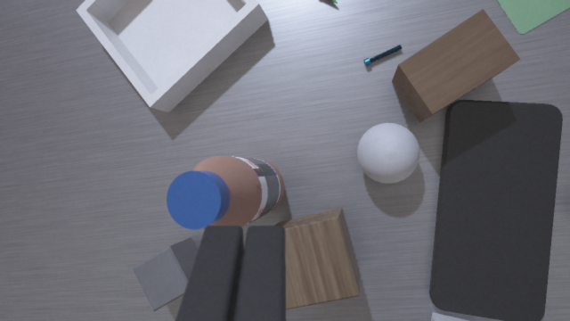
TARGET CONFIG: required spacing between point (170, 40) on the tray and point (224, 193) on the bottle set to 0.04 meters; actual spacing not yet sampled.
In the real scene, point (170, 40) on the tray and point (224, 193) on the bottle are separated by 0.19 meters, point to point.
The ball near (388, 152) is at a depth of 0.23 meters.
